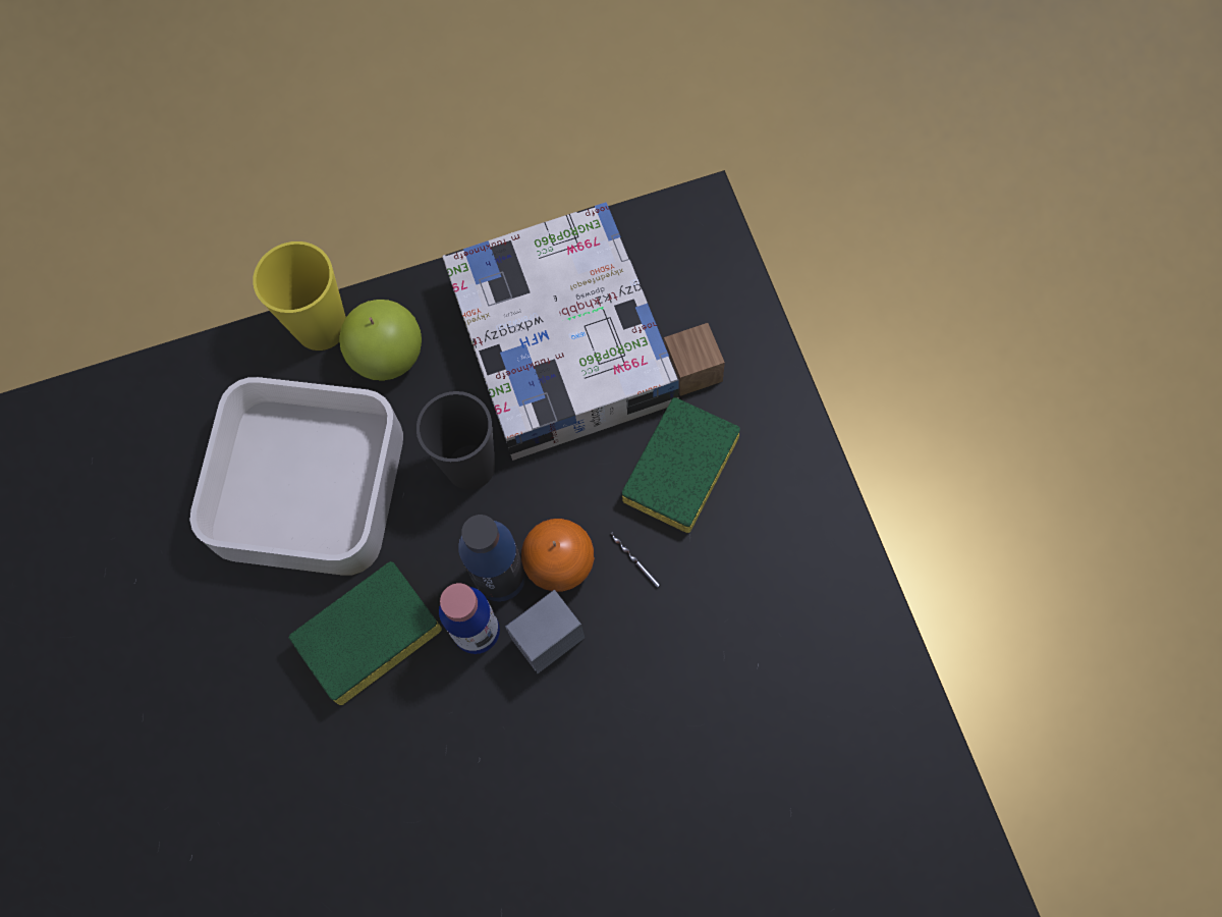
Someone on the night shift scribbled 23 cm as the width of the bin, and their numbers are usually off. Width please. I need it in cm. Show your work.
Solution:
Depth ≈ 121.4 cm
Edge pixels: (204, 463), (393, 487)
Span in the image = √((393 − 204)² + (487 − 463)²) = 191 px
Focal length ≈ 1300 px
True span = depth × span in the image ÷ focal length = 121.4 × 191 ÷ 1300 = 17.8 cm
